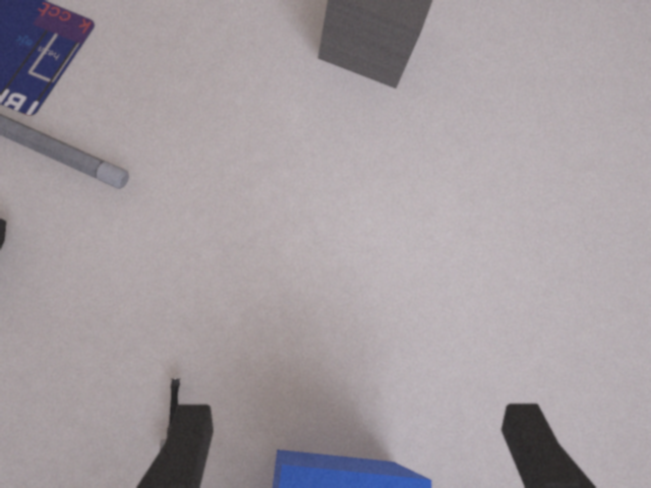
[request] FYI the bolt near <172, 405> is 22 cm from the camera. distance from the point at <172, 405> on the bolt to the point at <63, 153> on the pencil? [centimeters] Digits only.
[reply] 13.1
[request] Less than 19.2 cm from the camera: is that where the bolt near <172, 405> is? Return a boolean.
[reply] false
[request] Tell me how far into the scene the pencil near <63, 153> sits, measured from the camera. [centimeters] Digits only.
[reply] 24.4
